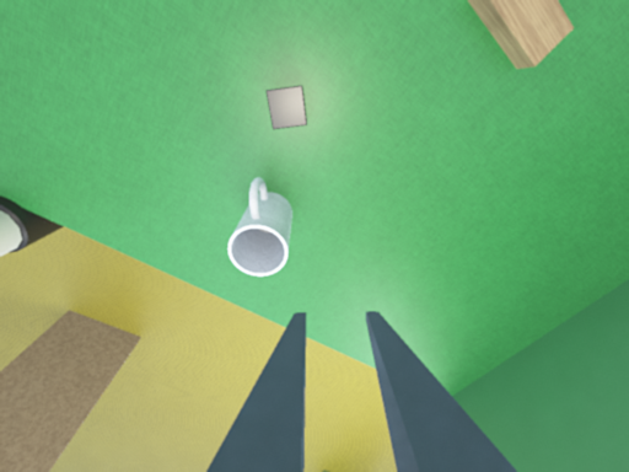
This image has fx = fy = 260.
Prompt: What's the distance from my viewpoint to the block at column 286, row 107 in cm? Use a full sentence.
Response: The range from the camera to the block at column 286, row 107 is 30cm.

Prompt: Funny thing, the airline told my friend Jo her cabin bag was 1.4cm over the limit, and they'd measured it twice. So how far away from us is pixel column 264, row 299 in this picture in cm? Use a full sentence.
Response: The distance between the lens and pixel column 264, row 299 is 48cm.

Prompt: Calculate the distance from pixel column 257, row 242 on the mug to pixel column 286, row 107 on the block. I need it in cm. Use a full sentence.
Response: The distance from pixel column 257, row 242 on the mug to pixel column 286, row 107 on the block is 18cm.

